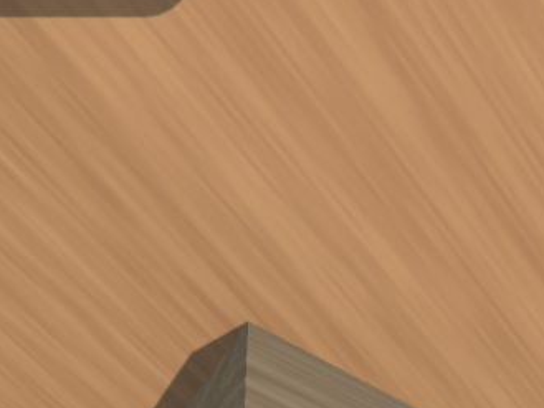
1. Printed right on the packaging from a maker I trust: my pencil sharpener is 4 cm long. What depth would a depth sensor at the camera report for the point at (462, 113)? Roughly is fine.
The depth of the point at (462, 113) is 12 cm.
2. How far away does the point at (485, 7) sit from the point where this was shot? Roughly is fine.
The distance between the lens and the point at (485, 7) is 12 cm.
